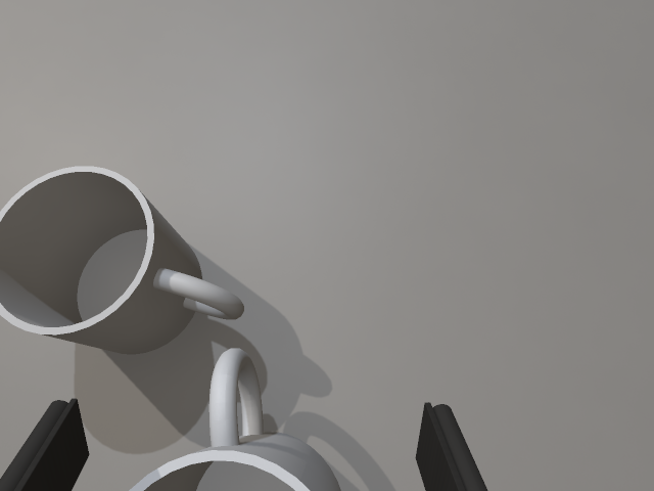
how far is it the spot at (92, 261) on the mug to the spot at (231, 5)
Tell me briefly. That's roughly 21.4 cm.
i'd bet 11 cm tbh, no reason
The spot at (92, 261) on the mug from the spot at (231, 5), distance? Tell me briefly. Somewhere around 21.4 cm.
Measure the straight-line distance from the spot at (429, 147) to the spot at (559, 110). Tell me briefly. It comes to 8.6 cm.
